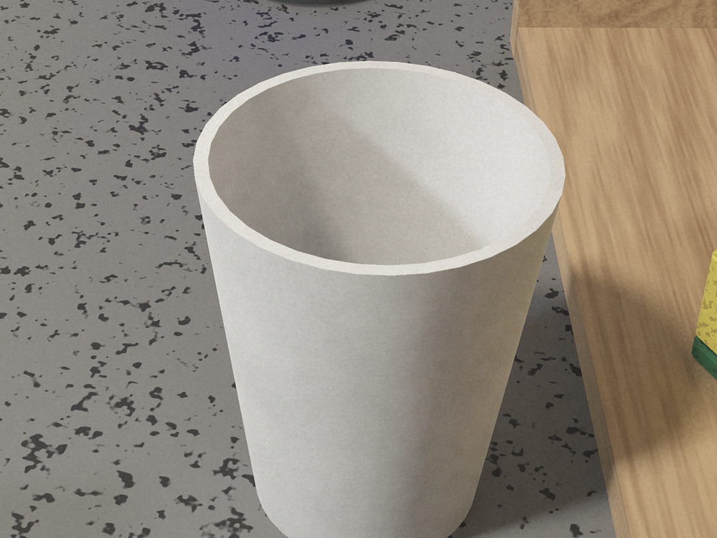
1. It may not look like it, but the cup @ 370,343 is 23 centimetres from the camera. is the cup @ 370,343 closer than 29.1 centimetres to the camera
Yes.
